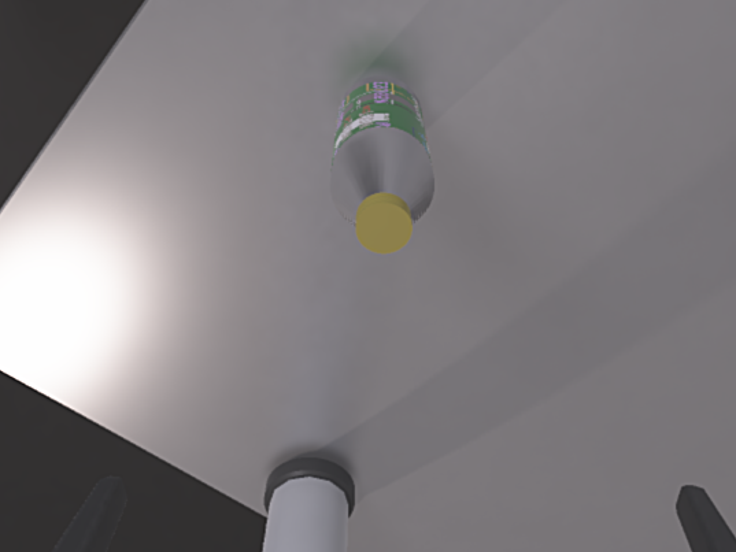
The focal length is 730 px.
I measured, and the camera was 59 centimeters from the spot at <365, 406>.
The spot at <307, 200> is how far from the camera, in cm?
49.5
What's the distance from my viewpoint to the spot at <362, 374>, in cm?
57.3
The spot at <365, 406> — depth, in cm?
59
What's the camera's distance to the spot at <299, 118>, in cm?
46.5
